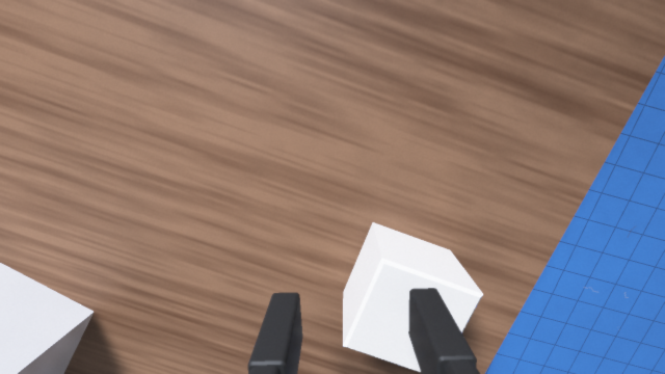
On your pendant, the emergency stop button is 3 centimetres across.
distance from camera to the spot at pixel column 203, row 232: 14 centimetres.
